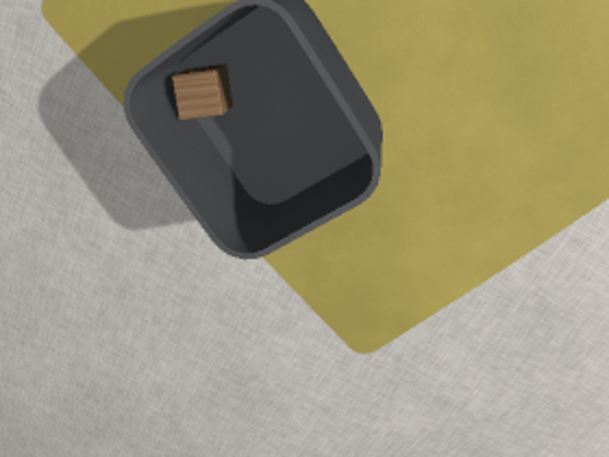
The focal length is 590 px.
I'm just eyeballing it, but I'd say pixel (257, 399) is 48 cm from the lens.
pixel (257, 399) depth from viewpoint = 37 cm
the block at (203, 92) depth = 27 cm
